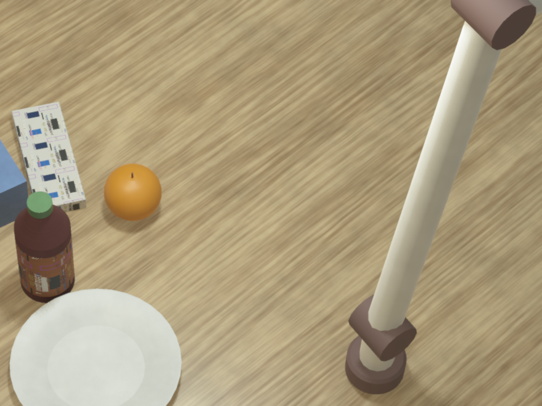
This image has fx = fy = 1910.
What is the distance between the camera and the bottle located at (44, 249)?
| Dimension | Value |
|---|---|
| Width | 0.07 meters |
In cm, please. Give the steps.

Actual span ≈ 7.0 cm (given)
Edges: (16, 250), (71, 243)
Span in the image = √((71 - 16)² + (250 - 243)²) = 55 px
Distance from the camera = focal length · actual span / span in the image = 1910 · 7.0 / 55 = 243.1 cm
